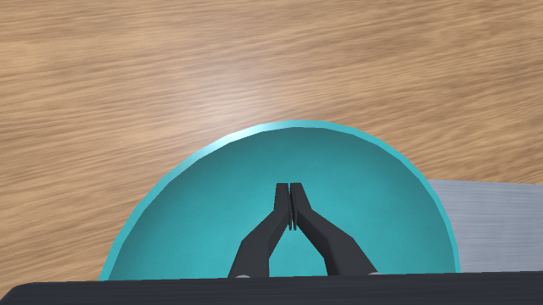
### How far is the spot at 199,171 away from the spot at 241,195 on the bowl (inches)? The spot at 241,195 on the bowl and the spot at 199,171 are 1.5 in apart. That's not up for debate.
1.5

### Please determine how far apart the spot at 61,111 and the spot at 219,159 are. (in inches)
3.9

